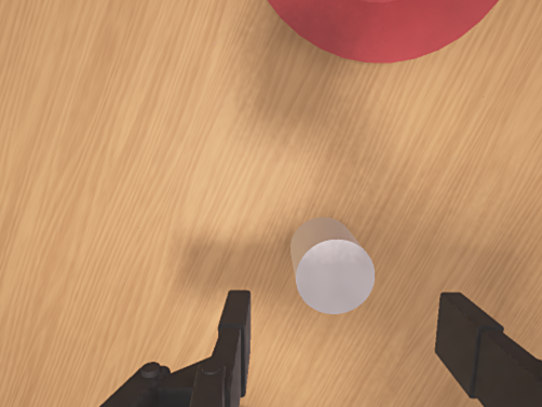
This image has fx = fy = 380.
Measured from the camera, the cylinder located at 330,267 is 18 centimetres away.
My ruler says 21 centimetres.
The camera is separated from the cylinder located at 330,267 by 21 centimetres.
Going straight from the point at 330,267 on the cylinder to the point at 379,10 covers 16 centimetres.
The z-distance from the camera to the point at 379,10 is 23 centimetres.
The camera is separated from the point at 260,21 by 24 centimetres.
